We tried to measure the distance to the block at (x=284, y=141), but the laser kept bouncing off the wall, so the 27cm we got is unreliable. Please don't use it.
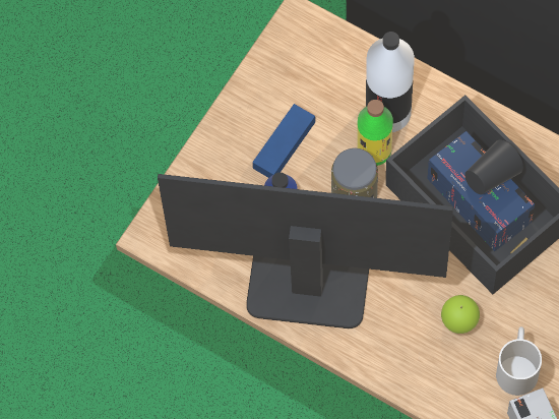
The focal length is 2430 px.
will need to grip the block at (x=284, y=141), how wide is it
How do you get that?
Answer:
Depth ≈ 464.2 cm
Edges: (272, 133), (295, 150)
Apparent span = √((295 − 272)² + (150 − 133)²) = 29 px
Actual span = depth × apparent span / focal length = 464.2 × 29 / 2430 = 5.5 cm
